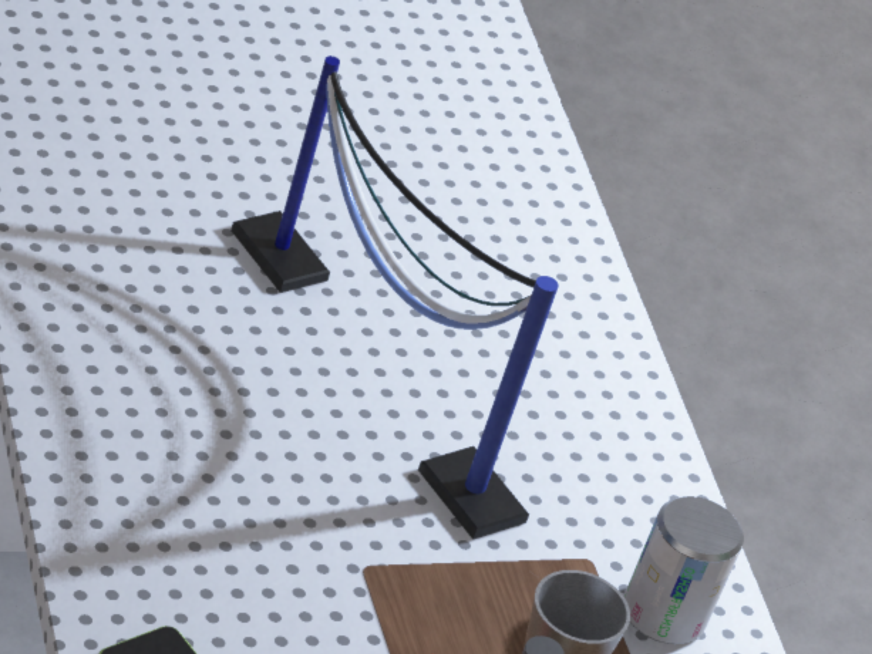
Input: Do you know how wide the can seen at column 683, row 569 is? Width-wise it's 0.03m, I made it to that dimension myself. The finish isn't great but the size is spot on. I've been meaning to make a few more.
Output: 0.03m
